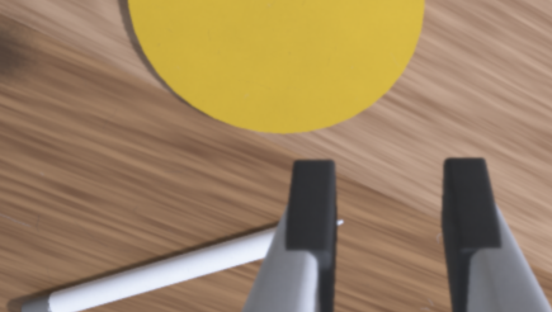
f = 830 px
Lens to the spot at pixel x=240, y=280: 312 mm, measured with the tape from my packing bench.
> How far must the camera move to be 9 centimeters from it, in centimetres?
22.2 centimeters
